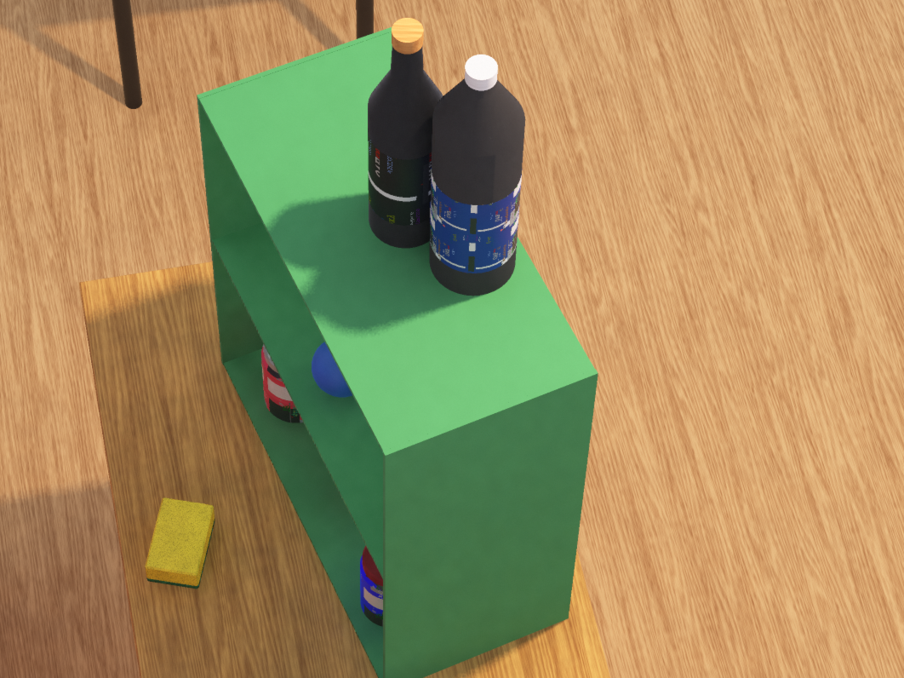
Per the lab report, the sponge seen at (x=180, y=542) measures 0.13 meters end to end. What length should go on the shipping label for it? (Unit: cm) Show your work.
Physical span ≈ 13.0 cm, as given
There's nothing to calculate: the length is 13.0 cm.
